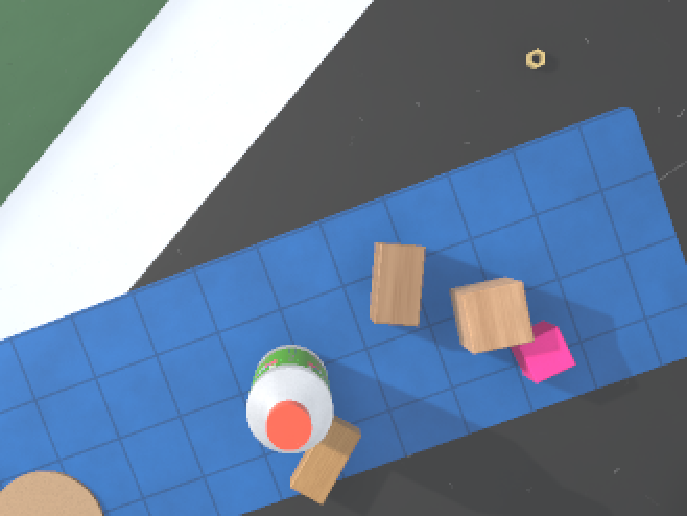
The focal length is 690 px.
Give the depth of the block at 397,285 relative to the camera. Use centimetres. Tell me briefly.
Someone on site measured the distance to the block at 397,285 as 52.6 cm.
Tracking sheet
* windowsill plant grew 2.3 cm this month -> The distance from the camera to the block at 397,285 is 52.6 cm.
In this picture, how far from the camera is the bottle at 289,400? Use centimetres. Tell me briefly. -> Along the camera's viewing axis, the bottle at 289,400 is 44.9 cm out.
